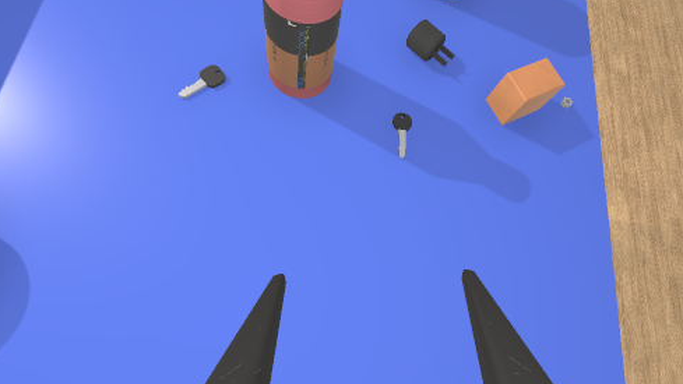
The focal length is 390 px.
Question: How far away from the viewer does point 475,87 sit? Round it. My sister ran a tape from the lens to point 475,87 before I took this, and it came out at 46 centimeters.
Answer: 46 centimeters

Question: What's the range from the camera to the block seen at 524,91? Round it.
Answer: 40 centimeters

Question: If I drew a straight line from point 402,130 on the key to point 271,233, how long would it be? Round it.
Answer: 18 centimeters

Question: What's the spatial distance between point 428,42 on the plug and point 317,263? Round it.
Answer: 27 centimeters

